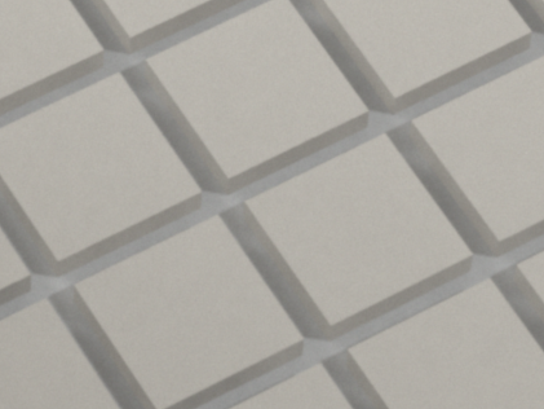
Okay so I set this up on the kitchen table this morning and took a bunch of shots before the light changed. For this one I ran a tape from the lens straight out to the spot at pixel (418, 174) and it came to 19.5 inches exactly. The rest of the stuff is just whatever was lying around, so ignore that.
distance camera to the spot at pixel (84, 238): 19.1 inches
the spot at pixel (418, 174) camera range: 19.5 inches
